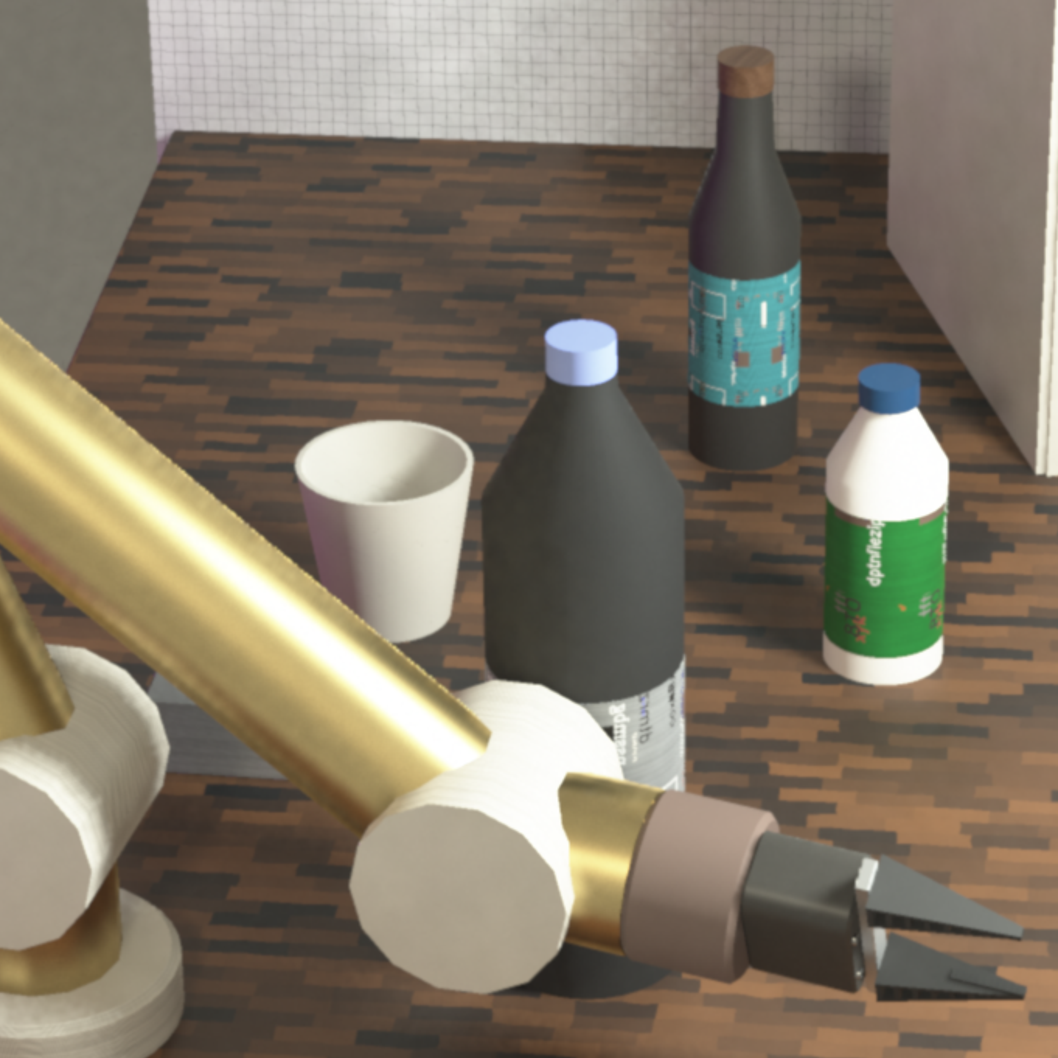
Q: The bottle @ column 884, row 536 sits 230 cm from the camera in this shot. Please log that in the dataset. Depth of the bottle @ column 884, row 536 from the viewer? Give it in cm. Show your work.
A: Depth = 230.0 cm (from the question)
Answer: 230.0 cm
